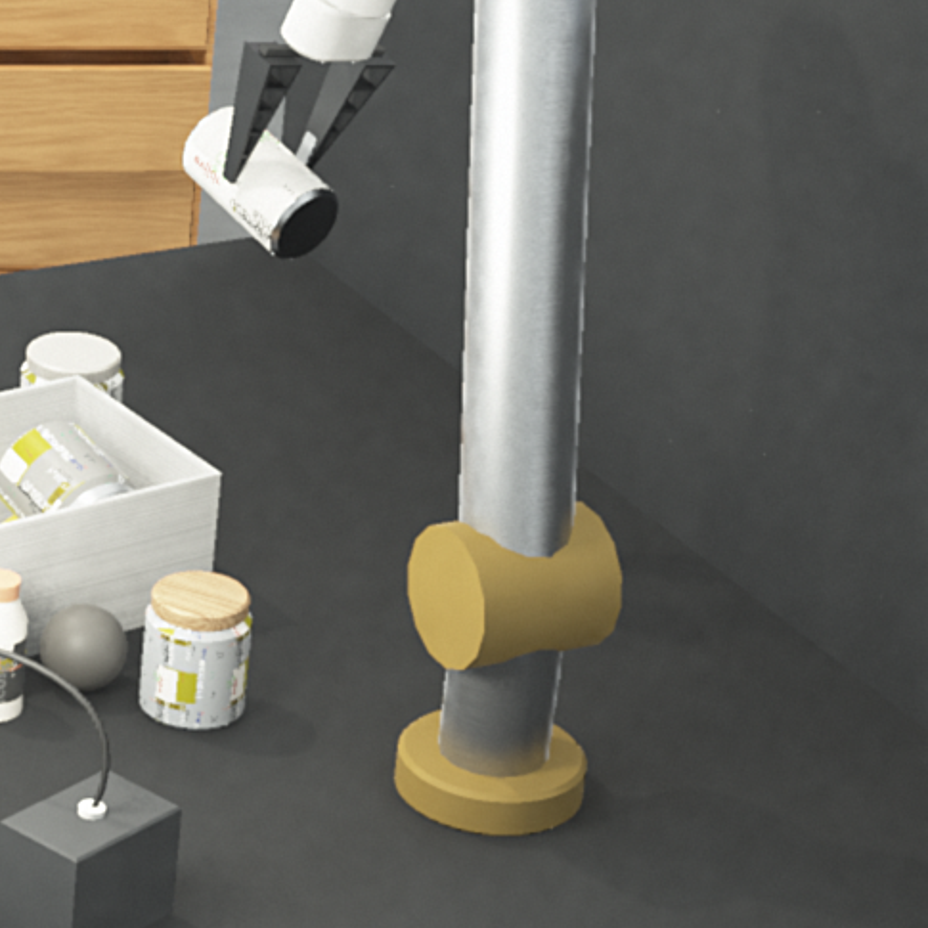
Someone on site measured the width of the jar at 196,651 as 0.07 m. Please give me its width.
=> 0.07 m
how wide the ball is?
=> 0.06 m wide.
